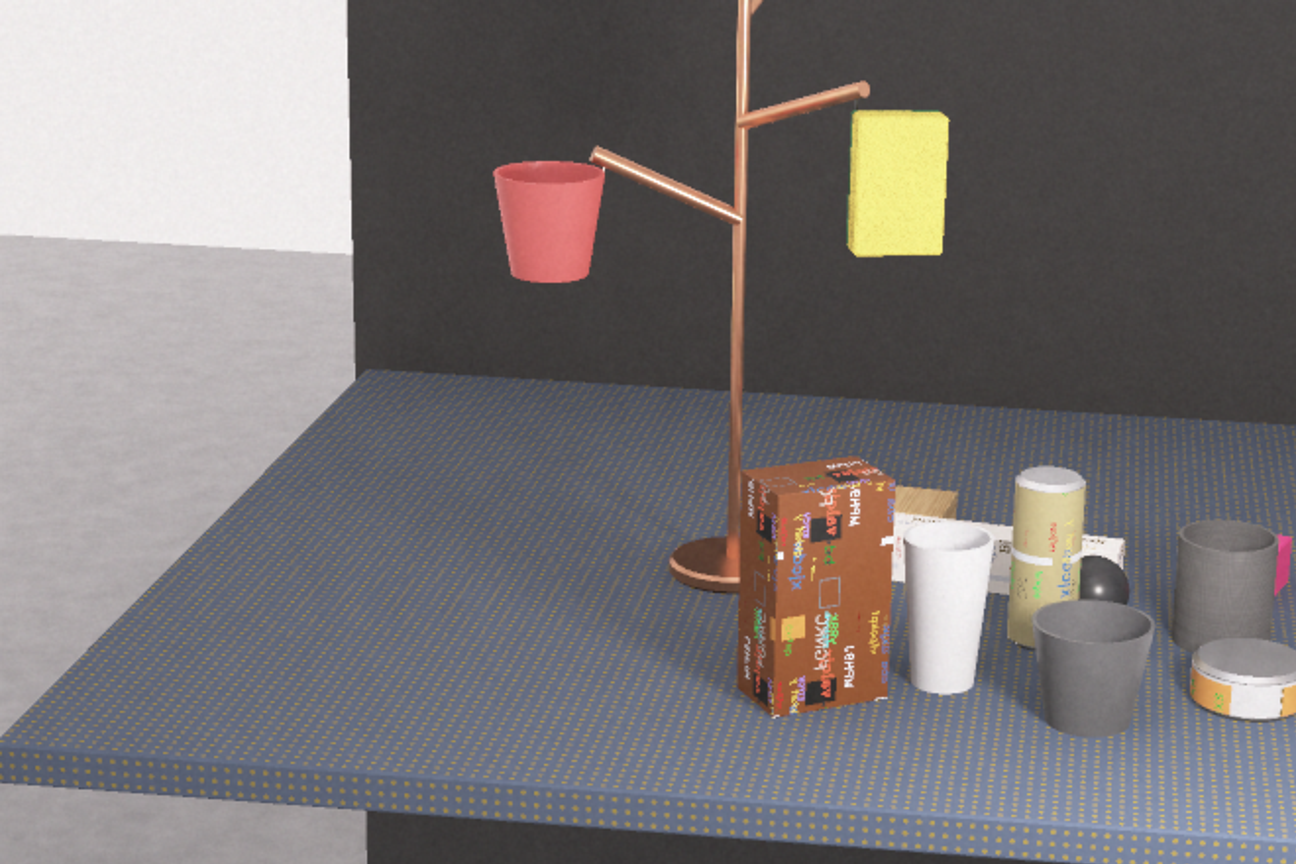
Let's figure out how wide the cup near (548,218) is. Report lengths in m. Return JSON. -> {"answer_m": 0.07}
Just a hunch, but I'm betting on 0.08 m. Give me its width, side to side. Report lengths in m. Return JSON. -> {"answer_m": 0.07}
